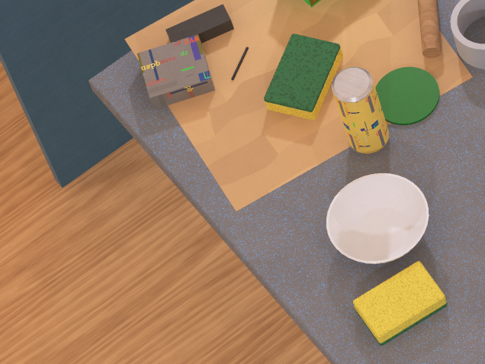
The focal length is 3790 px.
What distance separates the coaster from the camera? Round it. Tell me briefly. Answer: Approximately 4.9 meters.
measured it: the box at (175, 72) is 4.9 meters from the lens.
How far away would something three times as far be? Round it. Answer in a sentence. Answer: Going by the figure you gave, it's 14.7 meters.
